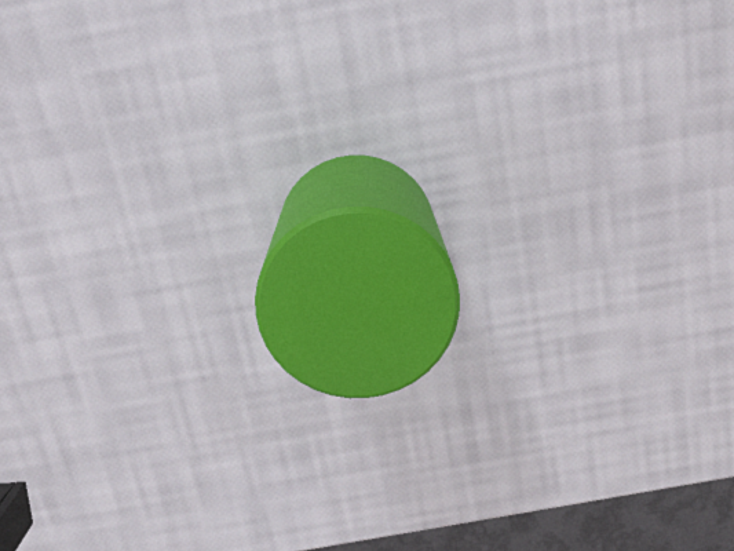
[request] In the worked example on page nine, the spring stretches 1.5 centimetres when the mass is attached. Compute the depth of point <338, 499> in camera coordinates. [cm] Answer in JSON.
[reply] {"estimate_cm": 23.6}
